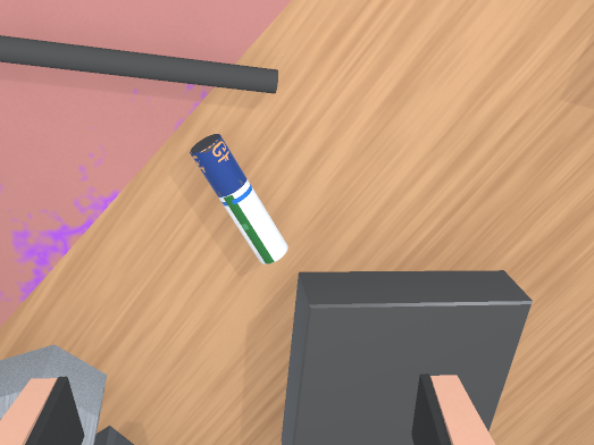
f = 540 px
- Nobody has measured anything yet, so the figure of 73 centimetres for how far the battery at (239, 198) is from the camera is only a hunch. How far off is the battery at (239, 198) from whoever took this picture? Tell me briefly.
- I'd say 16 centimetres.
